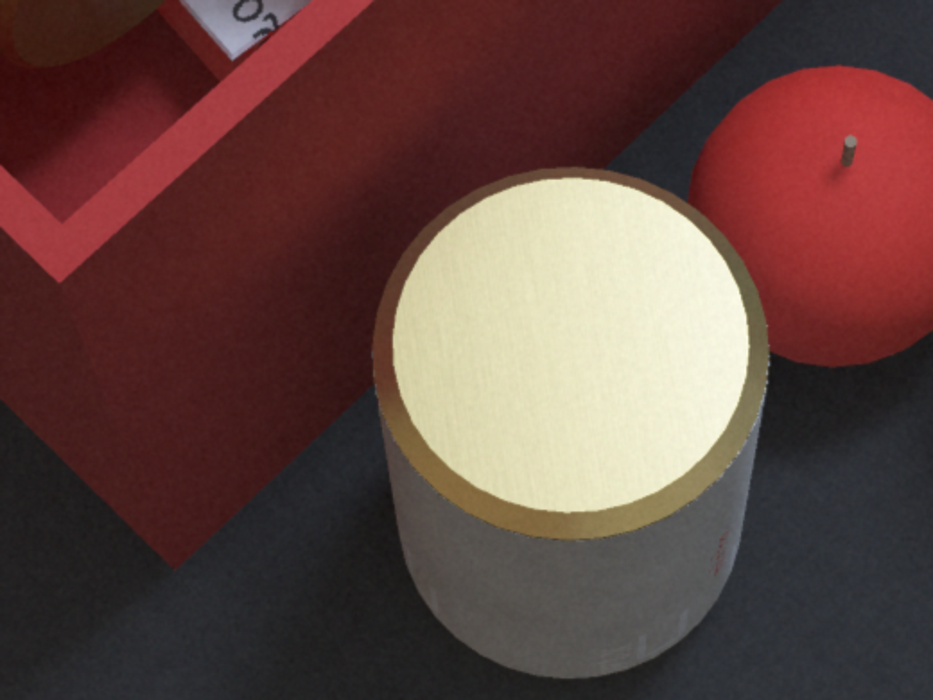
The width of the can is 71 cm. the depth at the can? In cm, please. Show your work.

71 cm can't be right, so I'll go by the picture.
Physical span ≈ 7.1 cm
Edge pixels: (378, 395), (754, 449)
Apparent span = √((754 - 378)² + (449 - 395)²) = 380 px
Focal length ≈ 3260 px
Distance from the camera = focal length · physical span / apparent span = 3260 · 7.1 / 380 = 60.9 cm
